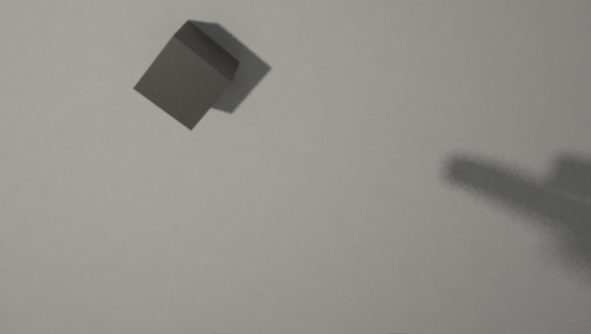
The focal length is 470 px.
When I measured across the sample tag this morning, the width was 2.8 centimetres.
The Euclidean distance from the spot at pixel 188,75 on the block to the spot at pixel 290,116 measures 7 centimetres.
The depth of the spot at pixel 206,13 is 25 centimetres.
